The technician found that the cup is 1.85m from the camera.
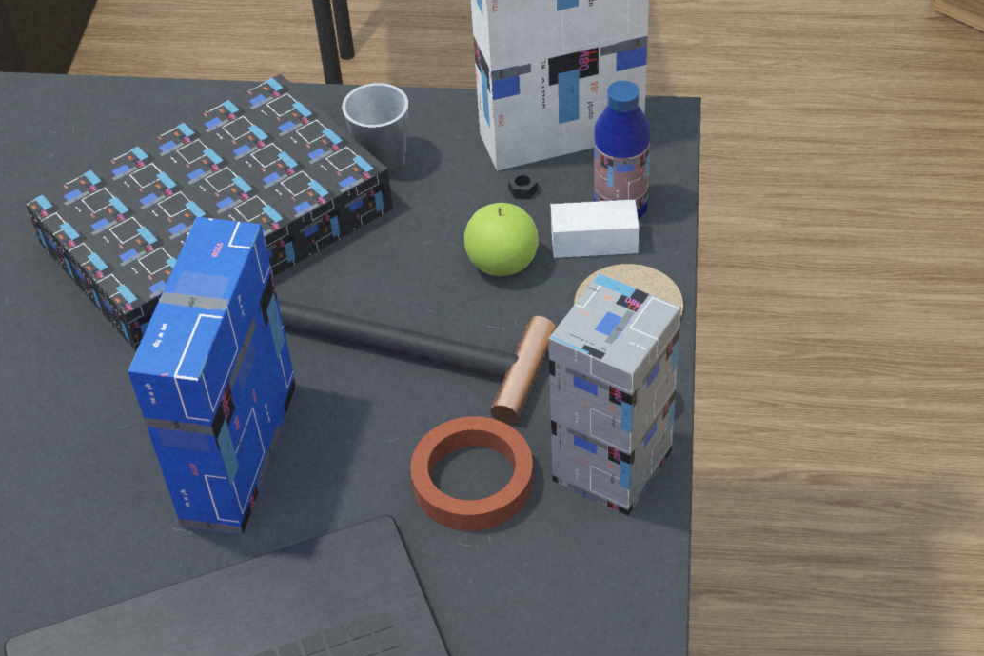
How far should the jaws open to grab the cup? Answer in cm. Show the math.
Depth ≈ 185.0 cm, as given
Endpoints: (349, 129), (406, 129)
Apparent size = 406 - 349 = 57 px
Focal length ≈ 1620 px
Actual size = depth * apparent size / focal length = 185.0 * 57 / 1620 = 6.5 cm
